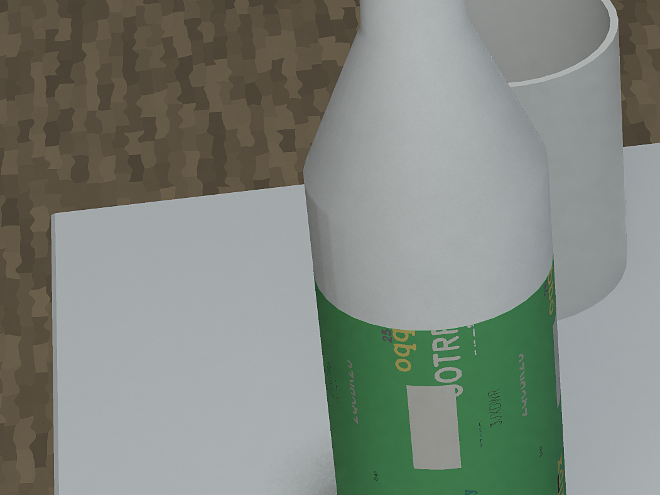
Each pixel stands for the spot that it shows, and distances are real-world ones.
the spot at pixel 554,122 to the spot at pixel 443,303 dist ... 0.22 m
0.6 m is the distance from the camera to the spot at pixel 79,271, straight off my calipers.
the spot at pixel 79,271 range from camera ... 0.6 m
